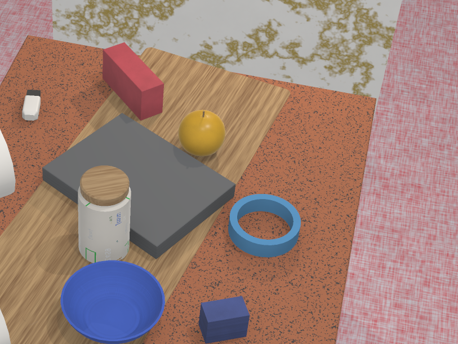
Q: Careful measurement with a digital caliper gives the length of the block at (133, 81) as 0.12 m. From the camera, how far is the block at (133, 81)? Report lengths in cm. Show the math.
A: Physical size ~ 12.0 cm (given)
Edges: (104, 49), (161, 112)
Apparent size = sqrt((161 - 104)**2 + (112 - 49)**2) = 85 px
Focal length ~ 1100 px
Depth = focal length * physical size / apparent size = 1100 * 12.0 / 85 = 155.3 cm
